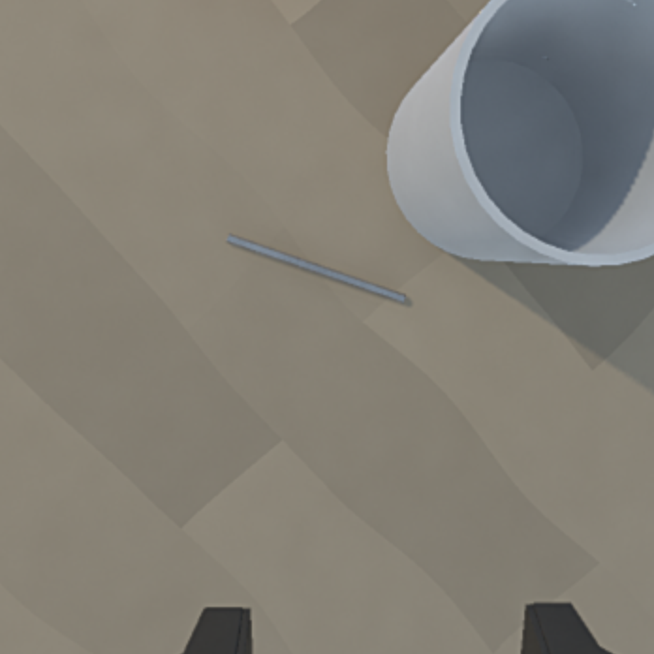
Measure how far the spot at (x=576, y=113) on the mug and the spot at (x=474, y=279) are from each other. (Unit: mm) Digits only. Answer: 81
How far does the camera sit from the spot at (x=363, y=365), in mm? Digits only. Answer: 326
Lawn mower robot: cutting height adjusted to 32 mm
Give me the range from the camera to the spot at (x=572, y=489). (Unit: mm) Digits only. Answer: 339
